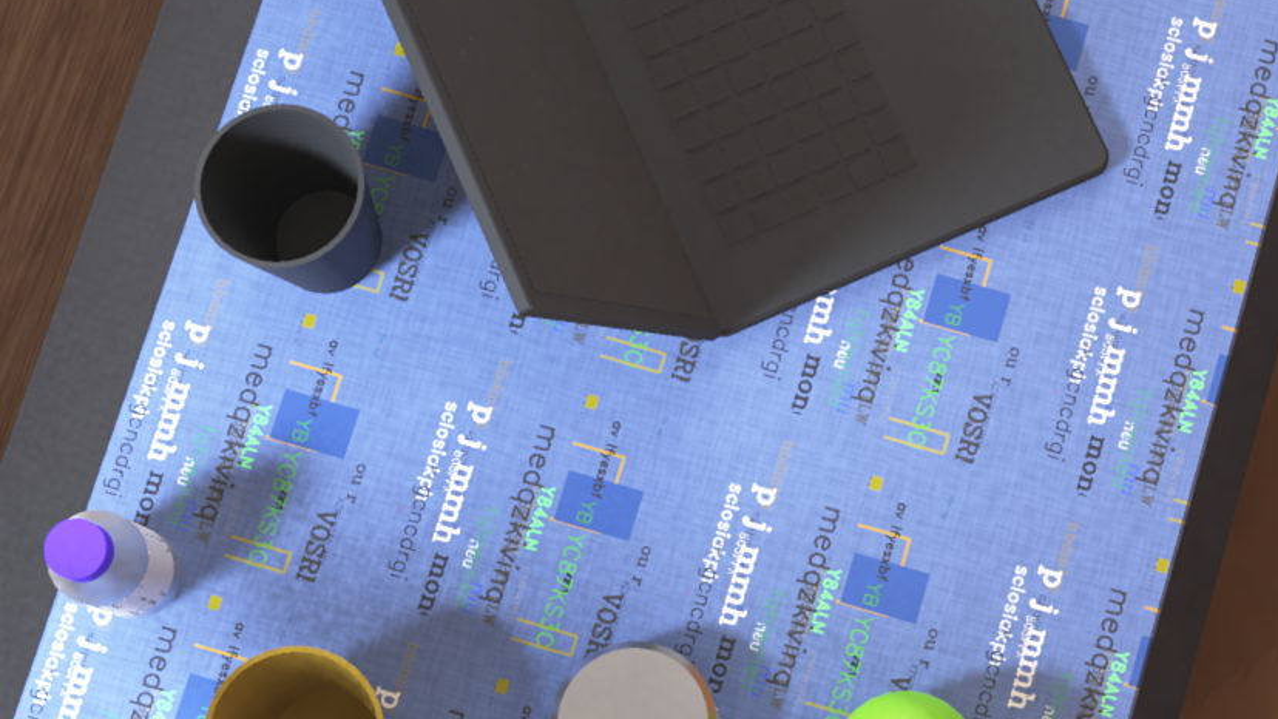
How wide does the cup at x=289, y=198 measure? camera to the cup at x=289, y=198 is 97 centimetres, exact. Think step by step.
Depth ≈ 97.0 cm, as given
Endpoints: (204, 151), (379, 232)
Size in pixels = √((379 − 204)² + (232 − 151)²) = 193 px
Focal length ≈ 2450 px
Actual size = depth × size in pixels / focal length = 97.0 × 193 / 2450 = 7.6 cm
